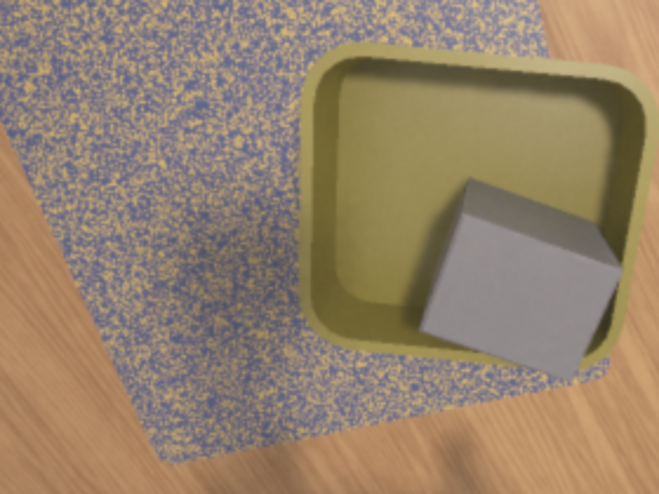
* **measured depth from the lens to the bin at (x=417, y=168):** 31.8 centimeters
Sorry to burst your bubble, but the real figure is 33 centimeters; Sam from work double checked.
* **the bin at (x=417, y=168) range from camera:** 33 centimeters
